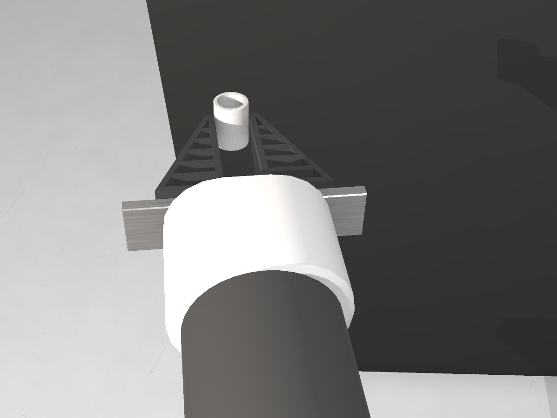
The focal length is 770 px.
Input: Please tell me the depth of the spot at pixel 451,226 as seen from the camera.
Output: Approximately 83.4 centimeters
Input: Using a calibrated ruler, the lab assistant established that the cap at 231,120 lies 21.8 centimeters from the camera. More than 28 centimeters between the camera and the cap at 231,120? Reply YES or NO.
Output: NO
